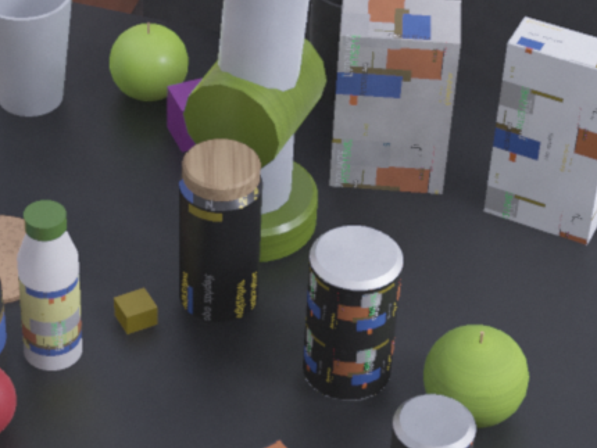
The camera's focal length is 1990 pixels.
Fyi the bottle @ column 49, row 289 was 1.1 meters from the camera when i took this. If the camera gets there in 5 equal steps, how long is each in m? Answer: 0.22
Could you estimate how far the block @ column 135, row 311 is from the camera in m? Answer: 1.16
